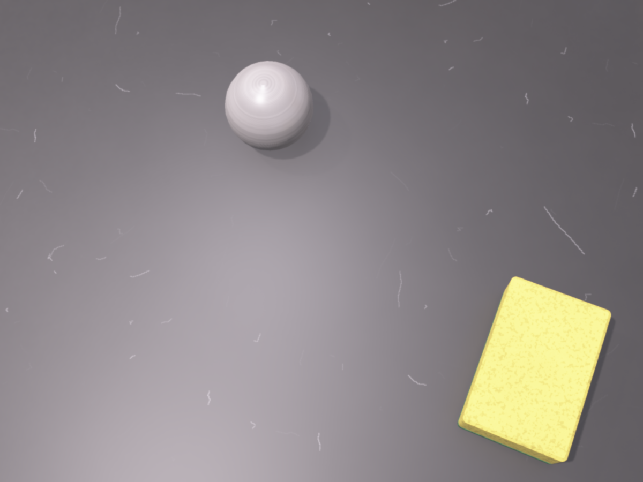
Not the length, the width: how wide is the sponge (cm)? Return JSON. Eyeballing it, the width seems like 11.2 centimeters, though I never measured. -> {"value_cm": 7}
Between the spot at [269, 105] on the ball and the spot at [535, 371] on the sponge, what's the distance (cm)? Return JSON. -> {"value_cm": 25.8}
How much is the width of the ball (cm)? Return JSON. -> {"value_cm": 6.5}
